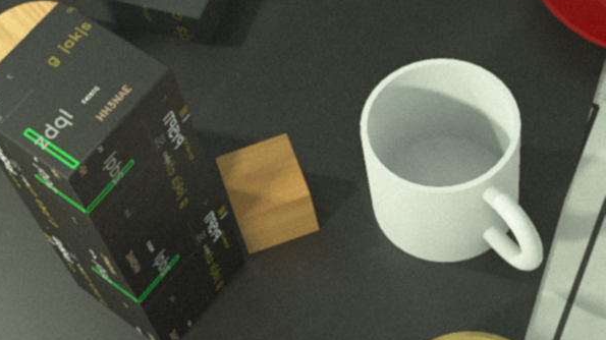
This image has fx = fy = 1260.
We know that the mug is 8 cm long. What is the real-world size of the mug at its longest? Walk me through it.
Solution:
Actual span ≈ 8.0 cm (as stated)
So the length is 8.0 cm.
